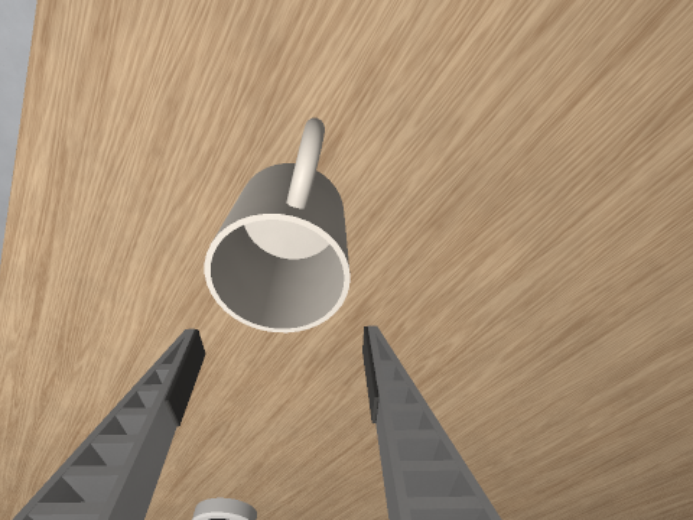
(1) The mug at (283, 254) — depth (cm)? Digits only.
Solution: 24.6
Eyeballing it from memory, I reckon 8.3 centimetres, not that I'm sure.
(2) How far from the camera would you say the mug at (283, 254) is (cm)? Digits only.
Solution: 24.6
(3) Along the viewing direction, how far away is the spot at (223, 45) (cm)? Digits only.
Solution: 17.8
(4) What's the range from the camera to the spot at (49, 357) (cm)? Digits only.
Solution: 29.9
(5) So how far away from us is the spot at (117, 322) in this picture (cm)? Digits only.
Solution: 28
